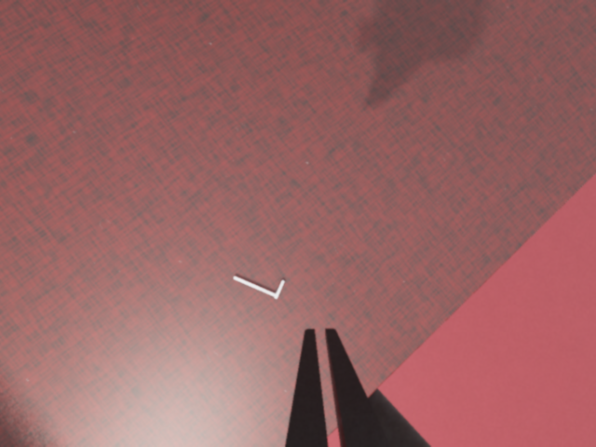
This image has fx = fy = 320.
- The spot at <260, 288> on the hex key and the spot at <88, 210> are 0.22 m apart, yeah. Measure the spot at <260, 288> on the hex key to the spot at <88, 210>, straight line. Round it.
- 0.22 m.
